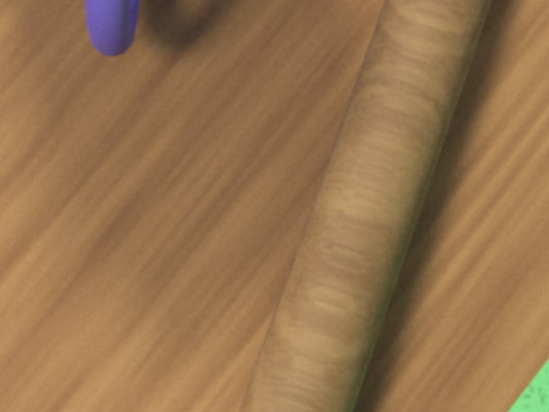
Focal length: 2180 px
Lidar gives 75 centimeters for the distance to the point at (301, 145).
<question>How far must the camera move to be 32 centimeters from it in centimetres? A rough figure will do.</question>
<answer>43</answer>
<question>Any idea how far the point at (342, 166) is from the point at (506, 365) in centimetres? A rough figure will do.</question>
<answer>9</answer>
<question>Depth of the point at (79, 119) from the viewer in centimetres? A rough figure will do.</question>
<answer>75</answer>
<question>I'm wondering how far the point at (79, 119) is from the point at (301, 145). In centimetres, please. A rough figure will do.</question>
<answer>8</answer>
